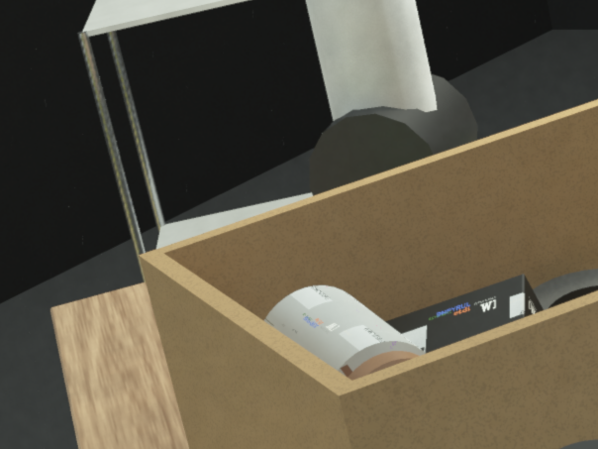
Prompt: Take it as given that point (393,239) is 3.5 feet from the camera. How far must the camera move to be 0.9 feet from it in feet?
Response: 2.6 feet

